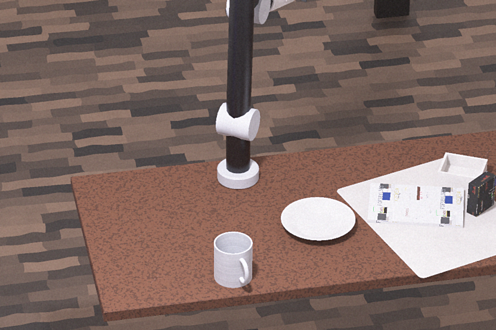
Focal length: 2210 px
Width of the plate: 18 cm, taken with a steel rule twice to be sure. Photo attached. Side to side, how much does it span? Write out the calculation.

True span = 18.0 cm (from the question)
There's nothing to calculate: the width is 18.0 cm.
